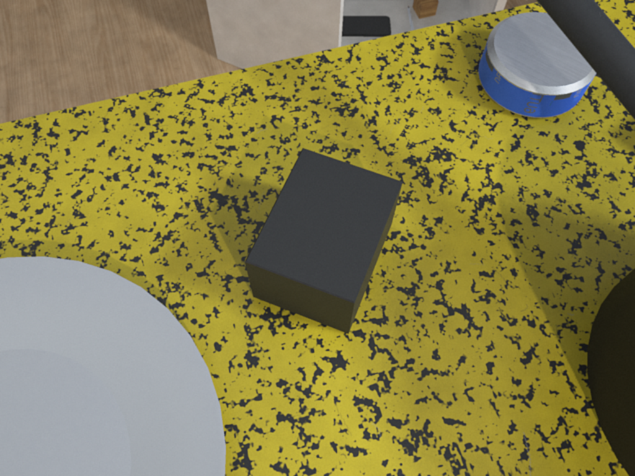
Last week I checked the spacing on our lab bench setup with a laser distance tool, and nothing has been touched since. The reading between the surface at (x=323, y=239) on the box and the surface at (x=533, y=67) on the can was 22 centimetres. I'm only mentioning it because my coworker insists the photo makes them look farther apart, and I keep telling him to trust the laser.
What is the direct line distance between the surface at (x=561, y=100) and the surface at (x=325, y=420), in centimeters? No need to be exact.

approx. 29 centimetres

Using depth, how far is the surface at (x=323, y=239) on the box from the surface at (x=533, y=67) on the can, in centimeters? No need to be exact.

22 centimetres

